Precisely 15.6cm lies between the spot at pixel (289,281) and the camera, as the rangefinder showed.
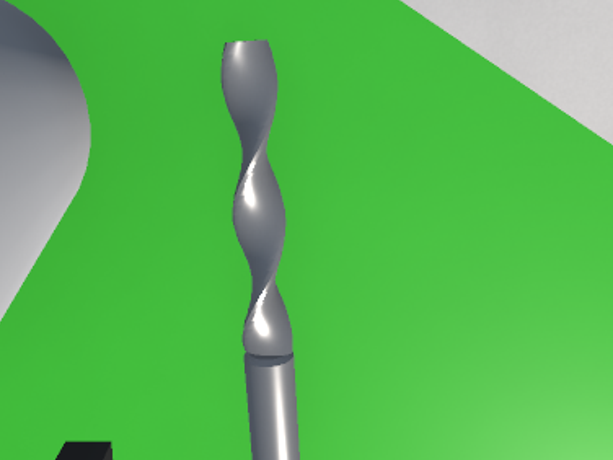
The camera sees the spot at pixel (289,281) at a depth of 15.6cm.
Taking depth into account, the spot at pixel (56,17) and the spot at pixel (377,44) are 6.8cm apart.
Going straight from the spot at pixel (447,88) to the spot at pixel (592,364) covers 7.4cm.
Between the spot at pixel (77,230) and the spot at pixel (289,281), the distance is 5.1cm.
